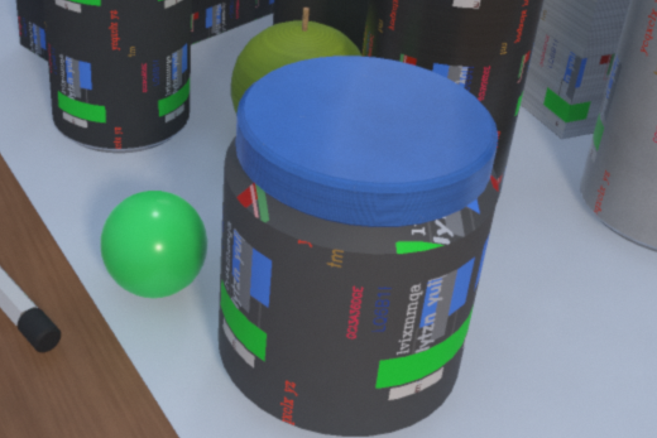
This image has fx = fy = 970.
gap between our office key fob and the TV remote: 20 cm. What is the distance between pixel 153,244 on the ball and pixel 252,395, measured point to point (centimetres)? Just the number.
6.3
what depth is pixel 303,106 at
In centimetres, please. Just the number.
29
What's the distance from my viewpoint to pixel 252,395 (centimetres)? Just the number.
31.8
